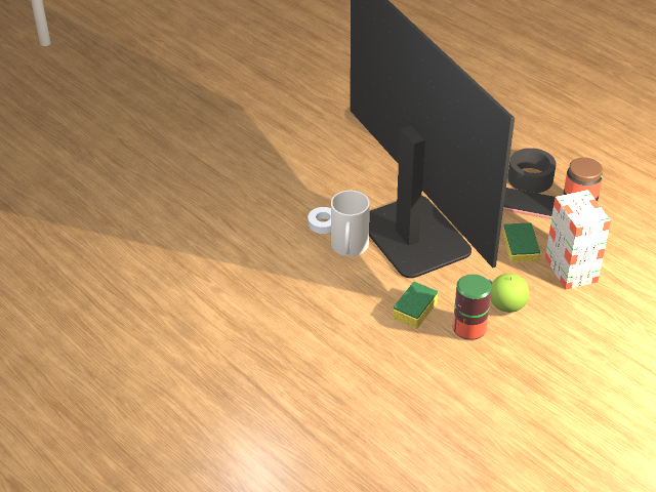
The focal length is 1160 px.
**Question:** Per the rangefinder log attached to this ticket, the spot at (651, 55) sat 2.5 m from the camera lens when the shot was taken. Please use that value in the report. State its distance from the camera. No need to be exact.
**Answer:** 2.5 m

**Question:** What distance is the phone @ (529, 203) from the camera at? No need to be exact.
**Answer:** 2.1 m

